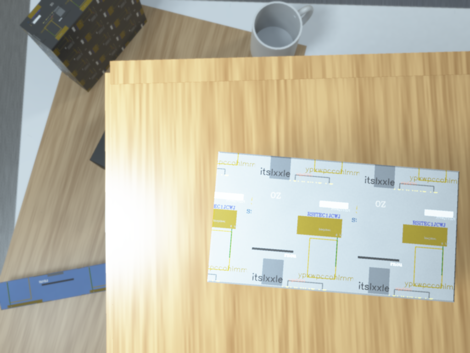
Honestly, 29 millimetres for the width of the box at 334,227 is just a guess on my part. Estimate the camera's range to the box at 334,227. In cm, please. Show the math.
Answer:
Actual span ≈ 7.0 cm
Edge pixels: (330, 292), (341, 162)
Span in pixels = √((341 - 330)² + (292 - 162)²) = 130 px
Focal length ≈ 640 px
Depth = focal length · actual span / span in pixels = 640 · 7.0 / 130 = 34.5 cm
